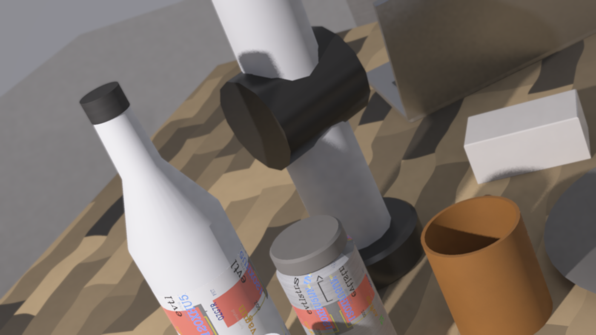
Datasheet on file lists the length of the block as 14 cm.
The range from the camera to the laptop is 120.6 cm.
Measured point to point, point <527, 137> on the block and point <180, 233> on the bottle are 46.6 cm apart.
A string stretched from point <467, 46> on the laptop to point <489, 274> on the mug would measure 52.7 cm.
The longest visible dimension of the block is 14 cm.
